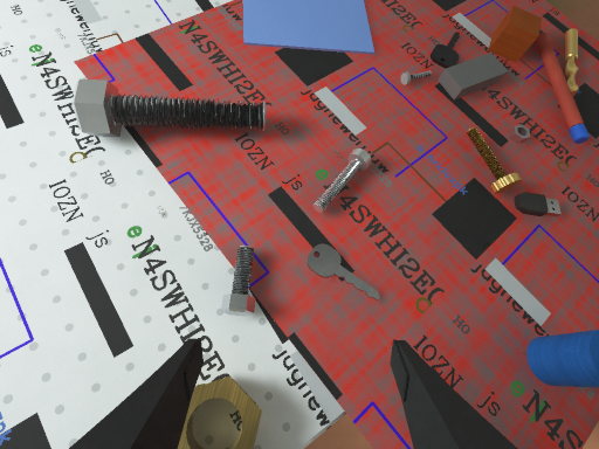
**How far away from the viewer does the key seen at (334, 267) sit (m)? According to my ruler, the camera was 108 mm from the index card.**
Estimated at 0.216 meters.

